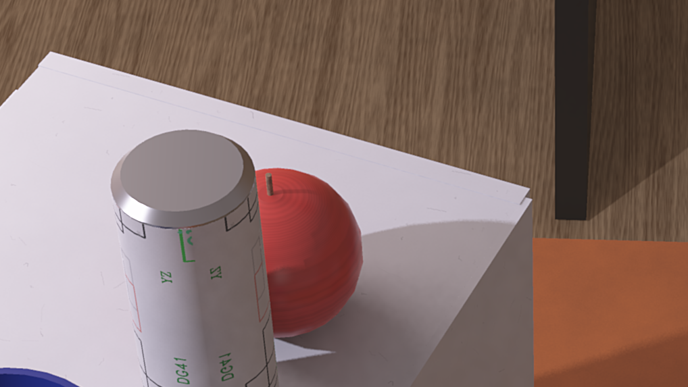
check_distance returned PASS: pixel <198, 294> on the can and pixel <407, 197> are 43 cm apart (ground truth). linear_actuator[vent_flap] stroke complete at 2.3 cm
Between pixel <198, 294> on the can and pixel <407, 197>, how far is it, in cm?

43 cm

